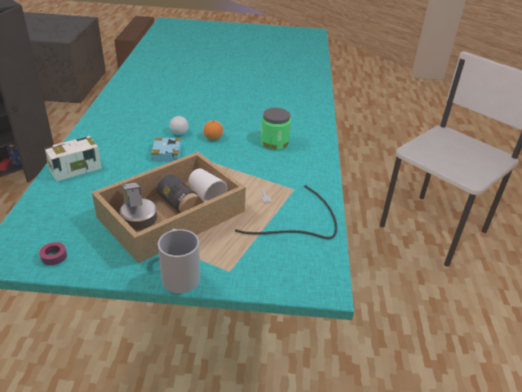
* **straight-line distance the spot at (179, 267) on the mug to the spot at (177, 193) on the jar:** 26 cm
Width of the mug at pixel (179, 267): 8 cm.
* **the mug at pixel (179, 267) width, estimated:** 8 cm
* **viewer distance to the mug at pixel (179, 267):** 103 cm
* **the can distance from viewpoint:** 122 cm
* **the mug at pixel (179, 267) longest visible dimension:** 13 cm
